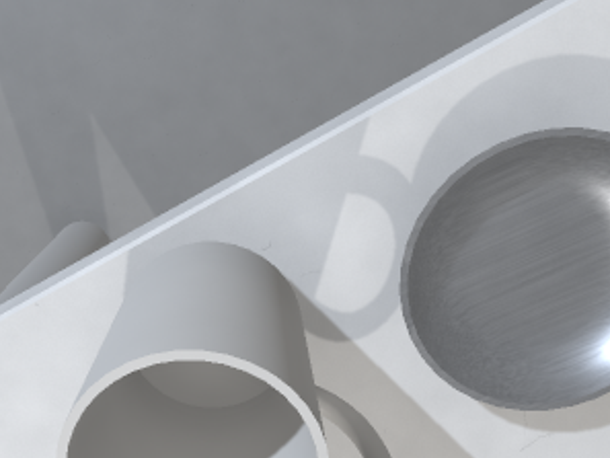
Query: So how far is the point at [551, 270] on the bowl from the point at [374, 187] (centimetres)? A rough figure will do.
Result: 8cm.
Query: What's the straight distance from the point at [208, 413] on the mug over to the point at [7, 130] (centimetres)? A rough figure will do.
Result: 89cm.
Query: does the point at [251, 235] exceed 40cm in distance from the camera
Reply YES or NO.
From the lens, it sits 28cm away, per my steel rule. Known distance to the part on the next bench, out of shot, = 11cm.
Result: NO.
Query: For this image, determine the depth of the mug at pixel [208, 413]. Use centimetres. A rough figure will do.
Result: 29cm.
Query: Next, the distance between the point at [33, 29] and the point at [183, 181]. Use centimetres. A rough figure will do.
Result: 33cm.
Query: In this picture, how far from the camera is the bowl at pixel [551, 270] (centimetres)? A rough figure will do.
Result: 29cm.
